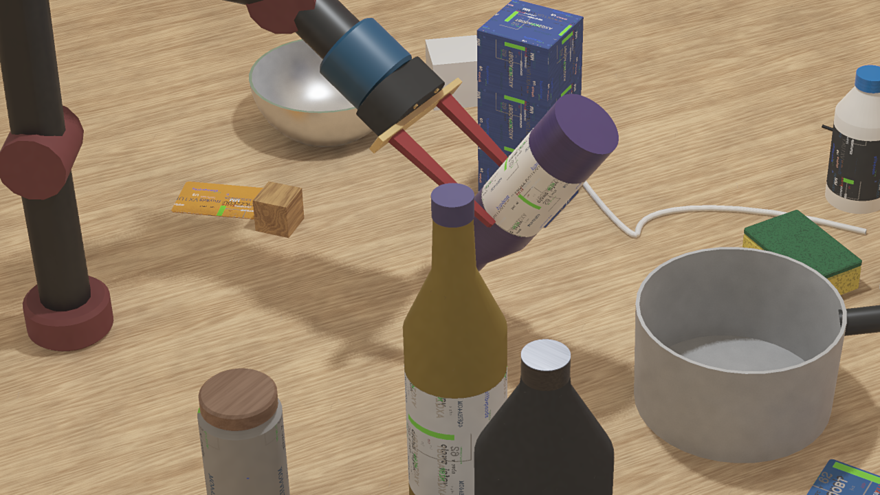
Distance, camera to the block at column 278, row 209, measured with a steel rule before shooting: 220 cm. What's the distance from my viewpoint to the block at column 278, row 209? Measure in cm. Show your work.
Distance from the camera: about 220.0 cm (your figure)
There's nothing to calculate: the depth is 220.0 cm.
